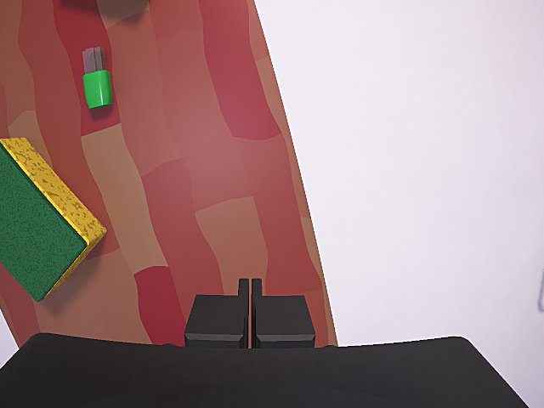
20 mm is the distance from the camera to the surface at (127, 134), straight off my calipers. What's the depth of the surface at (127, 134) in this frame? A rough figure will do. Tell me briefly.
Roughly 20 centimeters. The 20 mm figure must have the wrong number or unit.
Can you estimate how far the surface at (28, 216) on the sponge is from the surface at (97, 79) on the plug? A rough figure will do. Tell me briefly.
Looks like 9 centimeters.
